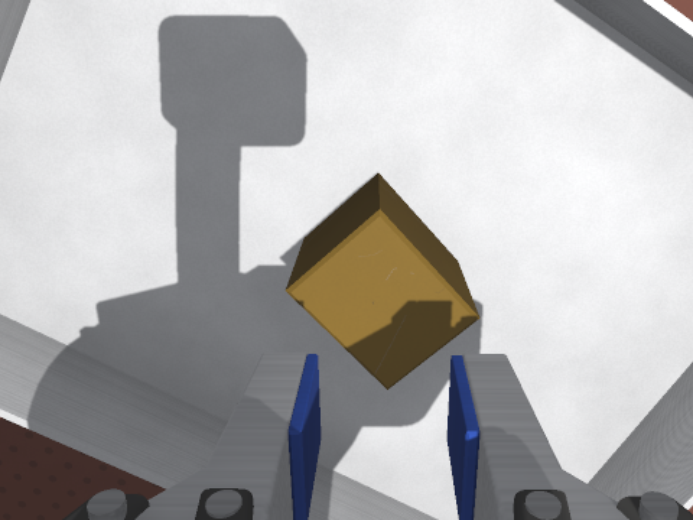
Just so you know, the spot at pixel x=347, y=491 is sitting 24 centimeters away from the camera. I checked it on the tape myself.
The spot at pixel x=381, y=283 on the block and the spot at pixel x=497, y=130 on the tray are 7.3 centimeters apart.
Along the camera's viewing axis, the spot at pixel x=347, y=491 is 24 centimeters out.
